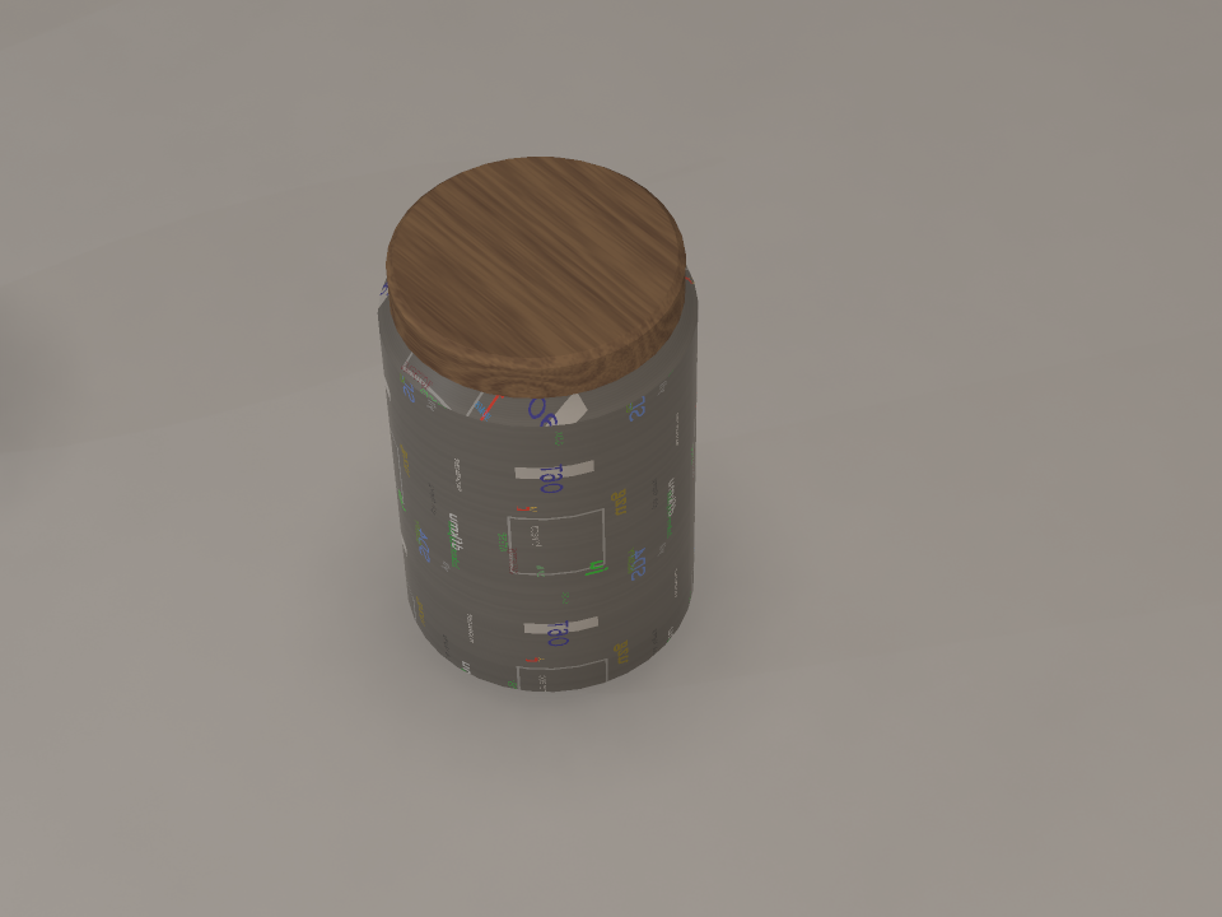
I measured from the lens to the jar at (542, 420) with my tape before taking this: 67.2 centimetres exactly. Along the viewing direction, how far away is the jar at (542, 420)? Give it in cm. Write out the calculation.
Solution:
Depth = 67.2 cm (as stated)
No estimate is needed, so the answer is 67.2 cm.
